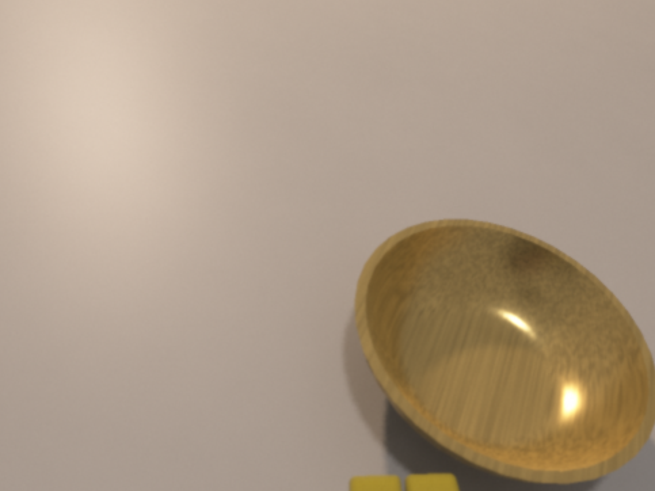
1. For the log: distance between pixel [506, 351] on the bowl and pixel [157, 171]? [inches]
5.4
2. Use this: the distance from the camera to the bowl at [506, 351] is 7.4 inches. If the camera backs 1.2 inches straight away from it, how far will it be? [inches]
8.6
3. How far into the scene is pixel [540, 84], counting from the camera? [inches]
13.2
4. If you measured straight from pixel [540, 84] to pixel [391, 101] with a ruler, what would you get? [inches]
4
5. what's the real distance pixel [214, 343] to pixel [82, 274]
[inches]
1.8
